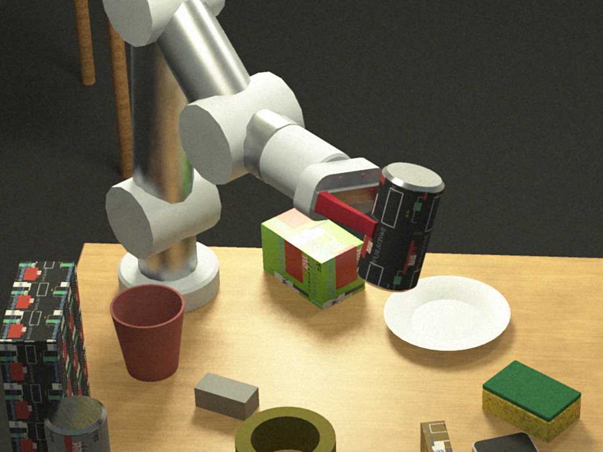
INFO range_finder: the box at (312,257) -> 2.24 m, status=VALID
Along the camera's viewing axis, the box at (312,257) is 2.24 m out.
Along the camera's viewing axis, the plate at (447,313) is 2.25 m out.
